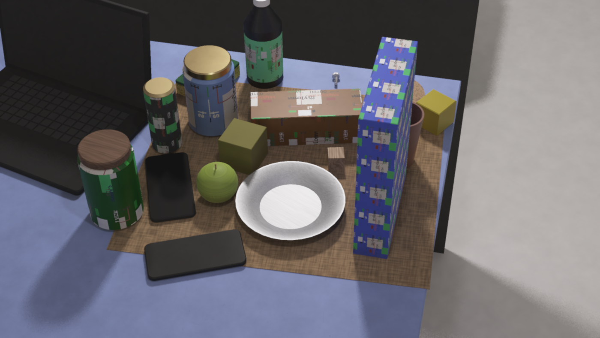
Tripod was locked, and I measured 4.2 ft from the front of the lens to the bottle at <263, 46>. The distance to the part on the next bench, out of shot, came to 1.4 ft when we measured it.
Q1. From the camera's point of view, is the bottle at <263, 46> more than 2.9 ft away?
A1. Yes.

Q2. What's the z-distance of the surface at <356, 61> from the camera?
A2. That's 5.2 ft.

